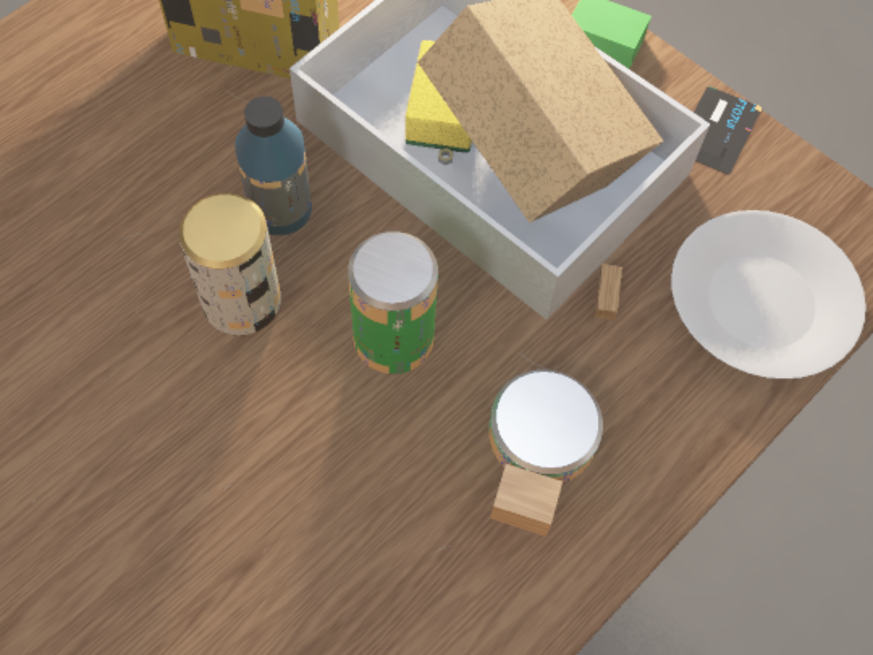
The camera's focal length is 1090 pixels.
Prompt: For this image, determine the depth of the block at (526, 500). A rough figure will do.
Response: The camera is 80 centimetres from the block at (526, 500).

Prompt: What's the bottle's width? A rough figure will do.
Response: Maybe 5 centimetres.

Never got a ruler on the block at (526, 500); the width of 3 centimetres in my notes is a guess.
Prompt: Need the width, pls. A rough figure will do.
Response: Looks like 4 centimetres.

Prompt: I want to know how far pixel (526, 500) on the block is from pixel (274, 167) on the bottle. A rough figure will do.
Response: About 32 centimetres.

